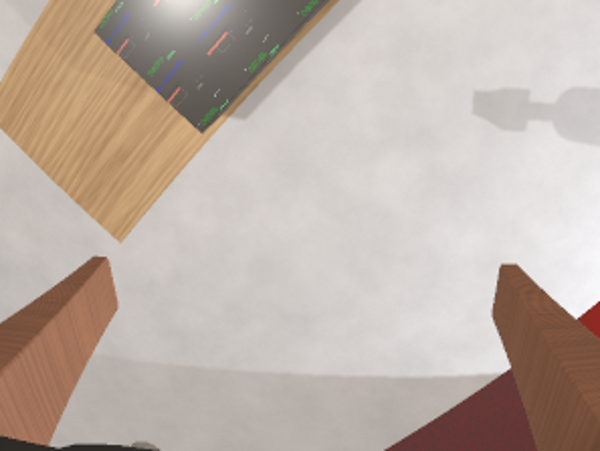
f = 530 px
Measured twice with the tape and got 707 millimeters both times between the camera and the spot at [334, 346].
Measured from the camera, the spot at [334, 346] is 707 millimeters away.
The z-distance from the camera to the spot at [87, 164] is 638 millimeters.
